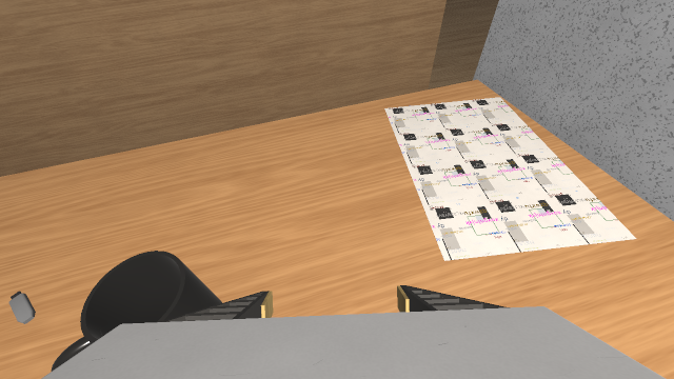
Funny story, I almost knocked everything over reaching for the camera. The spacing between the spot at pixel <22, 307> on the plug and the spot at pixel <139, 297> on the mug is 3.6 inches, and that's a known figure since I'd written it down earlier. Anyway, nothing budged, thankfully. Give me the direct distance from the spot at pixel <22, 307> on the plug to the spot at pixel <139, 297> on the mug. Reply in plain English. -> That's given as 3.6 inches.
